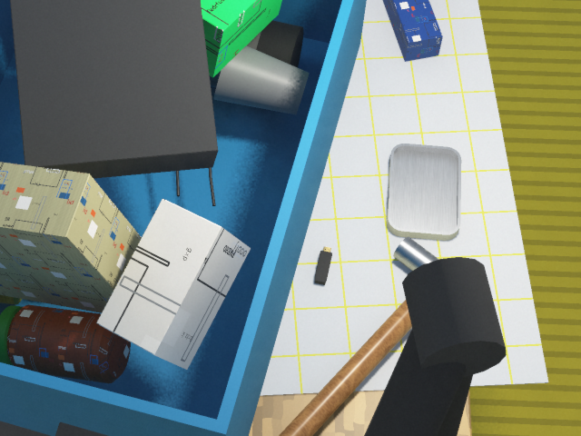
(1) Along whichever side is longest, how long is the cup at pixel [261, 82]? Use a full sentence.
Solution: The longest visible dimension of the cup at pixel [261, 82] is 9 cm.
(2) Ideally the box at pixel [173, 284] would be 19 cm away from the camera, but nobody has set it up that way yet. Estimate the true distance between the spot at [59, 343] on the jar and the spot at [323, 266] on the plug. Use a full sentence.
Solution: Between the spot at [59, 343] on the jar and the spot at [323, 266] on the plug, the distance is 33 cm.
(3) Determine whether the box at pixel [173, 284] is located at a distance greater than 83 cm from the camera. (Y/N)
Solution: Y
